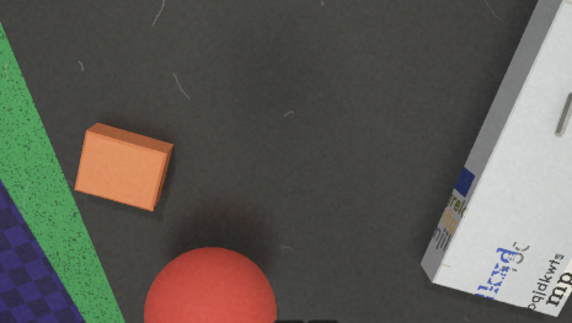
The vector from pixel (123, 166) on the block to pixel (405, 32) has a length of 5.9 inches.
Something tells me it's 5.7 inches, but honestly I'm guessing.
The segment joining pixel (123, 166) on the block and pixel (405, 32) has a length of 5.9 inches.
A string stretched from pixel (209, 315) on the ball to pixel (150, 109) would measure 4.2 inches.
